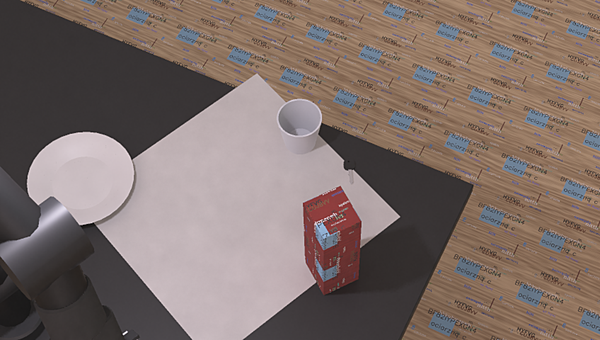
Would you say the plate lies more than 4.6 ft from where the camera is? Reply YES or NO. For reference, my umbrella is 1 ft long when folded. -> YES
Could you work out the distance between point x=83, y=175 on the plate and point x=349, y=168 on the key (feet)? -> 1.6 ft
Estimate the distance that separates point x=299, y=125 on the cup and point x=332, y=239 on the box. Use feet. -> 1.3 ft
